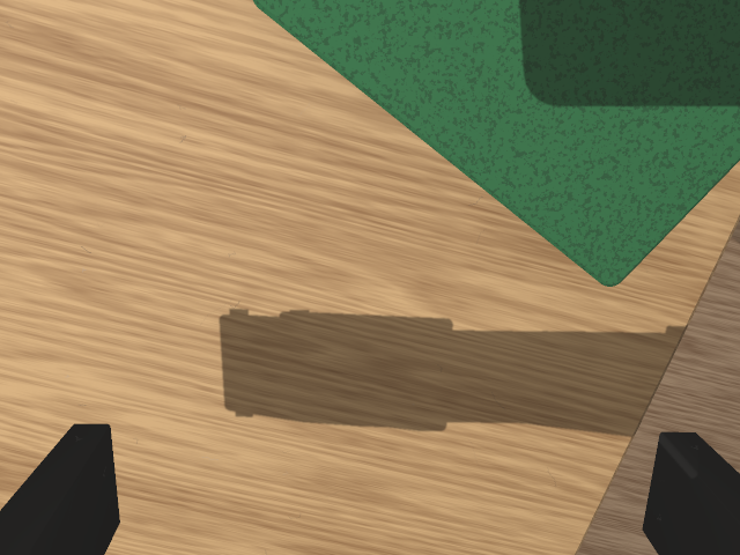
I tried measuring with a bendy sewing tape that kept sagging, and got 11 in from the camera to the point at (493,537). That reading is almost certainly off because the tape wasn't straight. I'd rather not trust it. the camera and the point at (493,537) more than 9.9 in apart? No.
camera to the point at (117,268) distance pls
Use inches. Approx. 7.1 in.
